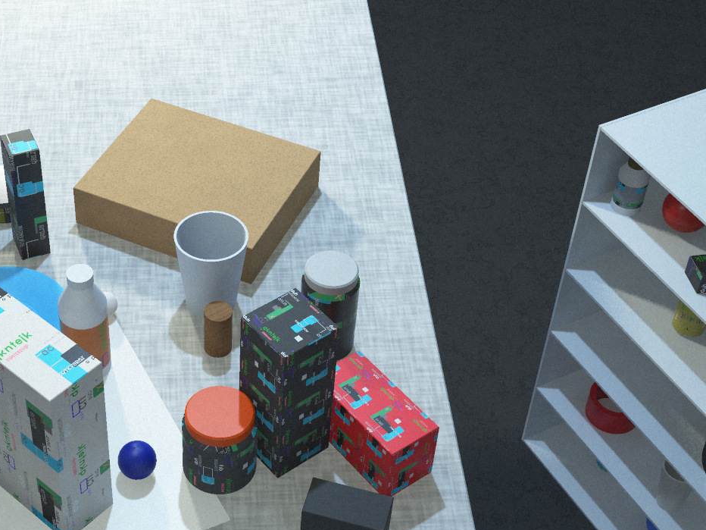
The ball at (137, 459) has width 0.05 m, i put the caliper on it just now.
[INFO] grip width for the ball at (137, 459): 0.05 m
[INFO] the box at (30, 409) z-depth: 1.67 m
